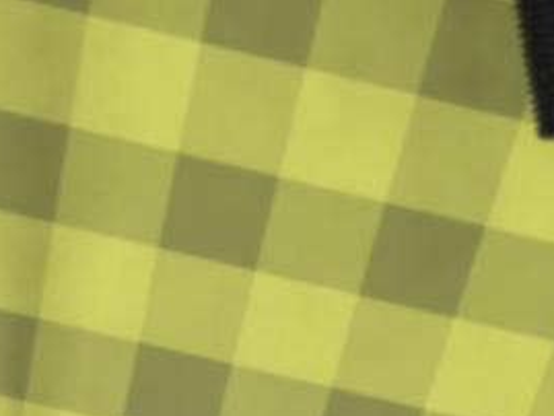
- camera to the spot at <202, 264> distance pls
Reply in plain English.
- Its depth is about 89mm.
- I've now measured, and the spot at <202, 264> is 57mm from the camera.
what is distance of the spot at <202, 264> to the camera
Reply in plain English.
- 57mm from the camera.
